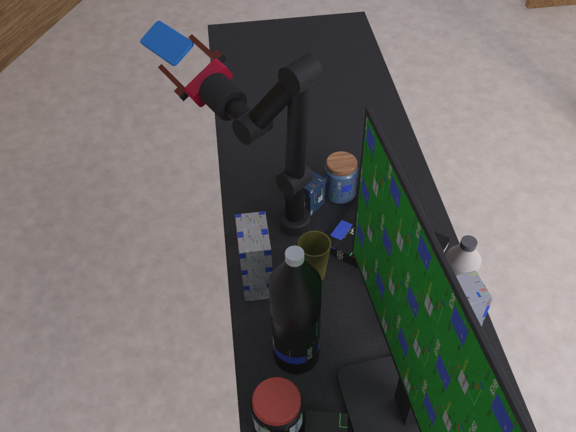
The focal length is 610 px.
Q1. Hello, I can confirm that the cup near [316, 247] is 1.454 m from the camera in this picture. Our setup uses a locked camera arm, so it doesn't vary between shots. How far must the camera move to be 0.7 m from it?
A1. 0.754 m.

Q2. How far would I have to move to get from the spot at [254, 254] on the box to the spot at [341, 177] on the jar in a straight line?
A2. Around 0.373 m.

